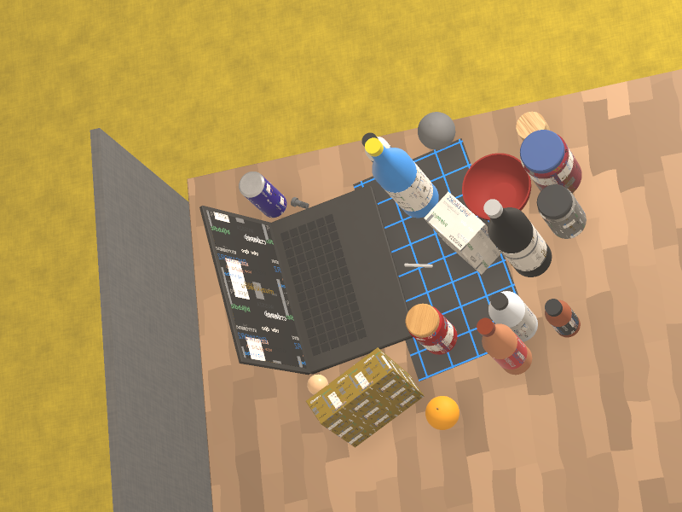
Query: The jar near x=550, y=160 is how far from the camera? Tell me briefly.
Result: Estimated at 3.72 m.
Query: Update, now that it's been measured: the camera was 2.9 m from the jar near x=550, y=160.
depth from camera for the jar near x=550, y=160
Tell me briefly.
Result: 2.9 m.
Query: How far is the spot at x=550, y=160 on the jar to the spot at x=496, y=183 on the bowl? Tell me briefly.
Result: Straight line: 0.16 m.
